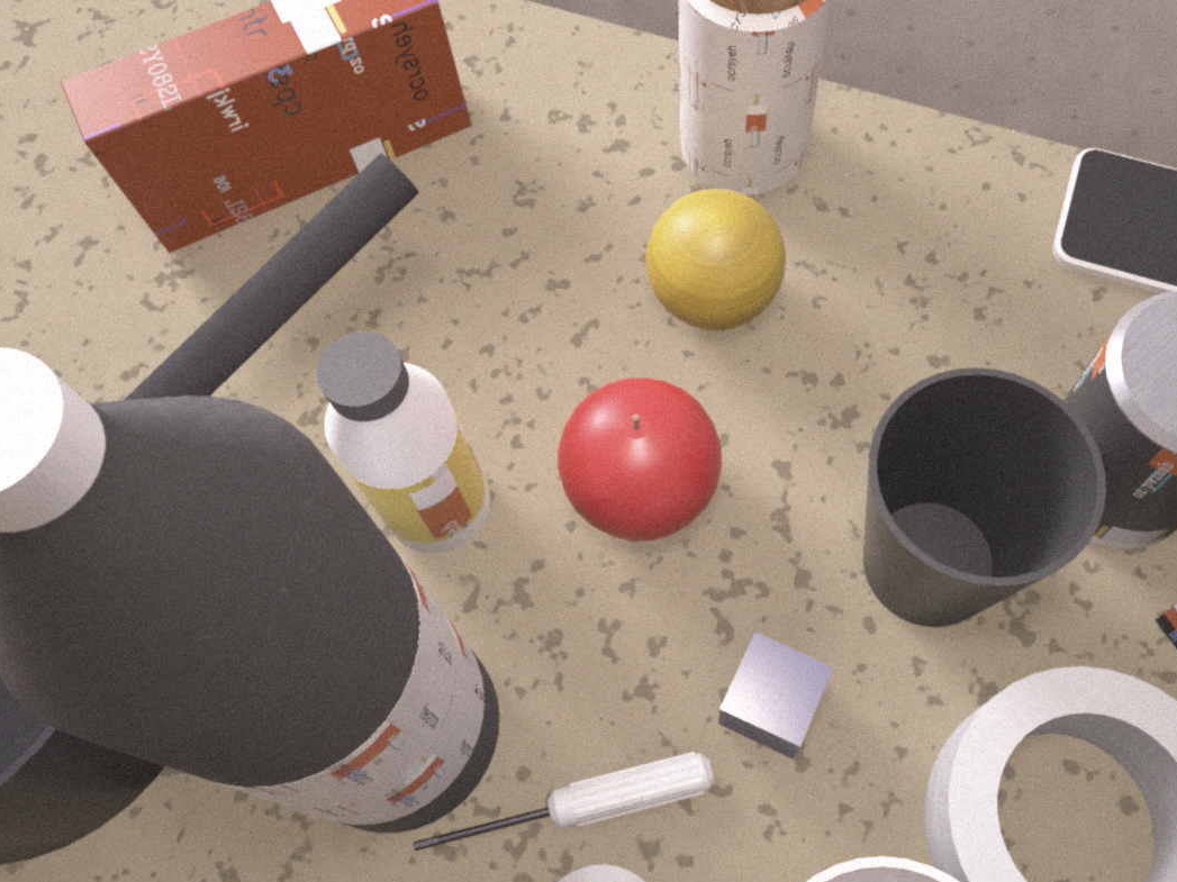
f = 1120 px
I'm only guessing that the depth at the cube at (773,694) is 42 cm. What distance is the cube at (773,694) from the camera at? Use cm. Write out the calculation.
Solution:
Real size ≈ 3.4 cm
Endpoints: (734, 677), (813, 713)
Size in the image = √((813 − 734)² + (713 − 677)²) = 87 px
Depth = focal length × real size ÷ size in the image = 1120 × 3.4 ÷ 87 = 43.8 cm
